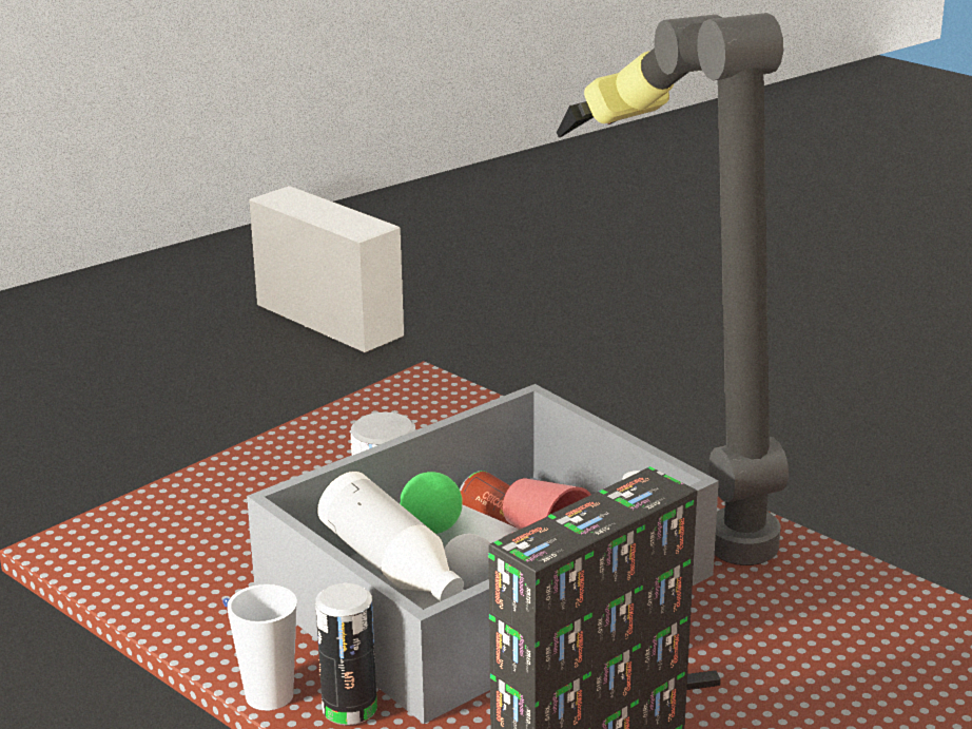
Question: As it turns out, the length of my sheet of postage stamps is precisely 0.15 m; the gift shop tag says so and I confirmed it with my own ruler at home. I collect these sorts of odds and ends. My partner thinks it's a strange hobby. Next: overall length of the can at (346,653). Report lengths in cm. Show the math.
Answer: Distance from the camera ≈ 164.5 cm
Opposite edges: (342, 583), (351, 725)
Span in pixels = √((351 - 342)² + (725 - 583)²) = 142 px
Focal length ≈ 1730 px
True span = distance from the camera × span in pixels / focal length = 164.5 × 142 / 1730 = 13.5 cm
